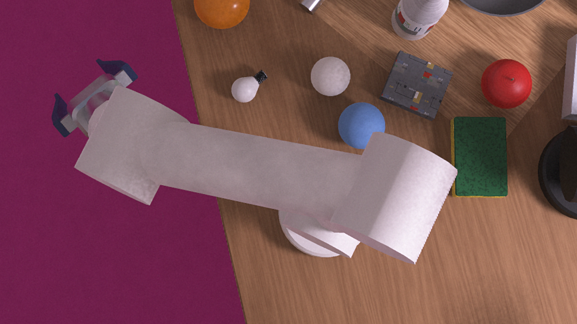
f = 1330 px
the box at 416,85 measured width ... 0.08m
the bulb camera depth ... 1.91m
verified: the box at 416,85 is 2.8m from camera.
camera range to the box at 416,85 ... 2.8m
